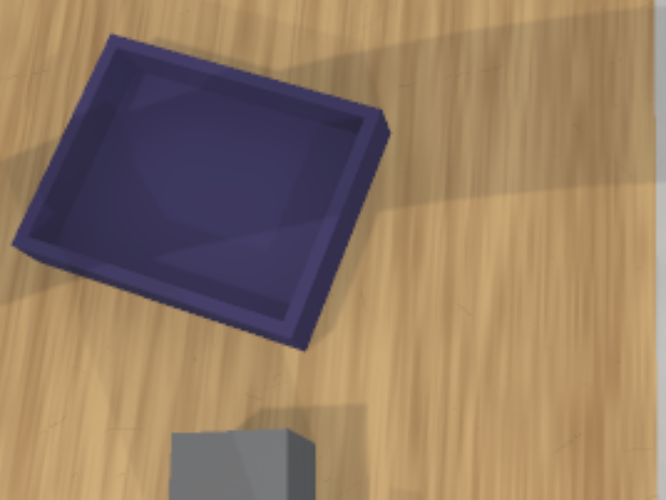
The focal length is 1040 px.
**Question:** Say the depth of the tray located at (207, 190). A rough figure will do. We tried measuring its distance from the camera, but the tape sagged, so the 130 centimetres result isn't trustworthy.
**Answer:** Approx. 46 centimetres

